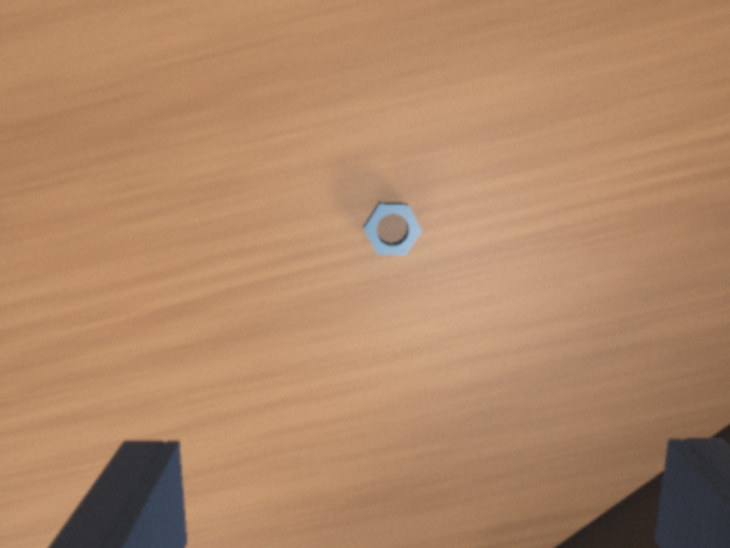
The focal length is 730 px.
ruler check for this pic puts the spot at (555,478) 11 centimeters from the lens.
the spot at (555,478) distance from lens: 11 centimeters
